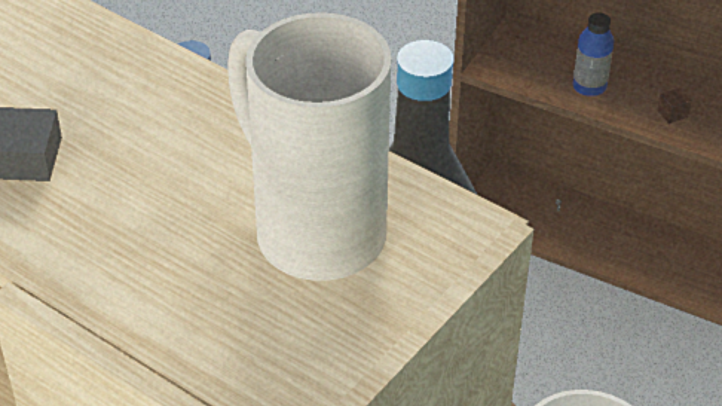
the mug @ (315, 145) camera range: 27.9 inches
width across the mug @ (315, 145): 2.5 inches
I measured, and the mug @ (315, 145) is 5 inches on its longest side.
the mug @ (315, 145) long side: 5 inches
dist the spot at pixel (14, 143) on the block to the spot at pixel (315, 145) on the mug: 7.5 inches
